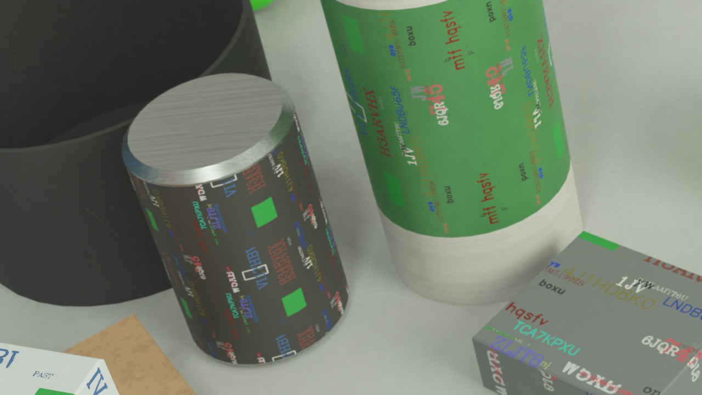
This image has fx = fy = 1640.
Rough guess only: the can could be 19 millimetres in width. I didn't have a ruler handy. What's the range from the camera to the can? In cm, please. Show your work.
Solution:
Physical size ≈ 7.2 cm
Endpoints: (157, 247), (319, 193)
Apparent size = √((319 - 157)² + (247 - 193)²) = 171 px
Depth = focal length · physical size / apparent size = 1640 · 7.2 / 171 = 69.1 cm
